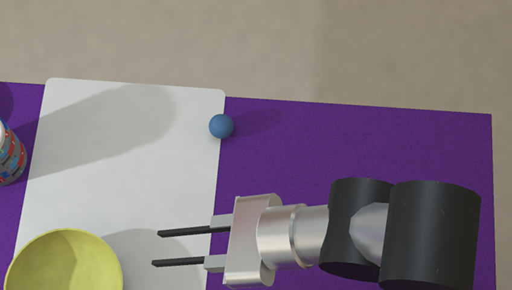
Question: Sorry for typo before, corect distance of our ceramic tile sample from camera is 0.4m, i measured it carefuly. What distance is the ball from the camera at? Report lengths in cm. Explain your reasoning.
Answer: Real size ≈ 3.8 cm
Edges: (209, 126), (233, 126)
Apparent size = 233 - 209 = 24 px
Focal length ≈ 810 px
Depth = focal length * real size / apparent size = 810 * 3.8 / 24 = 128.2 cm
